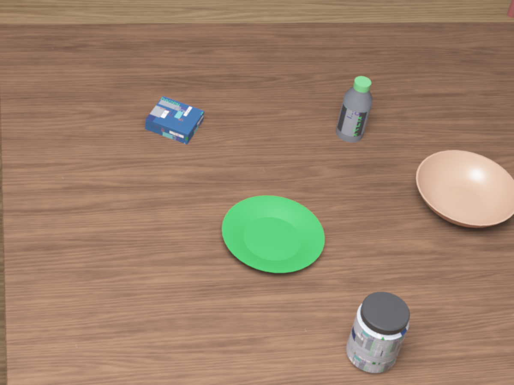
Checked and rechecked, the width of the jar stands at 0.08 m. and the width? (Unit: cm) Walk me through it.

Physical size ≈ 8.0 cm (your figure)
There's nothing to calculate: the width is 8.0 cm.
